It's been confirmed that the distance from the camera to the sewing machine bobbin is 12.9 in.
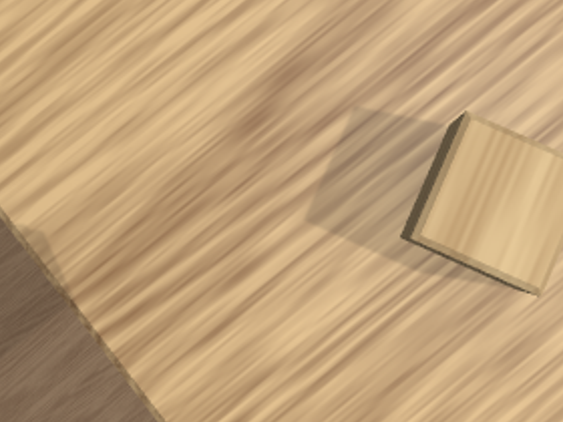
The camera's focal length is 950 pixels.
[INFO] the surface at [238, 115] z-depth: 8.5 in
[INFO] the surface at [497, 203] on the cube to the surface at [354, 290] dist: 1.7 in
